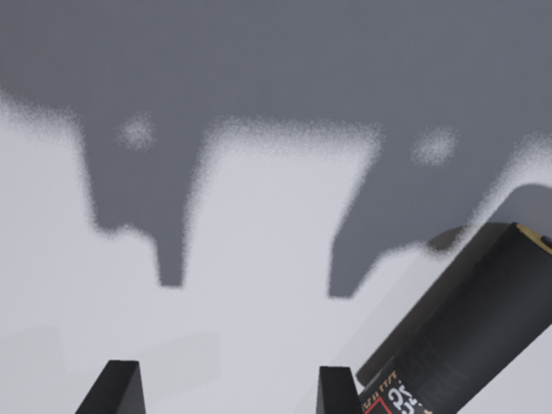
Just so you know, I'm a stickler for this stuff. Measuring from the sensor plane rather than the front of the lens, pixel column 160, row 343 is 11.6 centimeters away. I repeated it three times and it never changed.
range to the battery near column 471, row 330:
8.8 centimeters.
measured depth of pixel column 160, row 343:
11.6 centimeters.
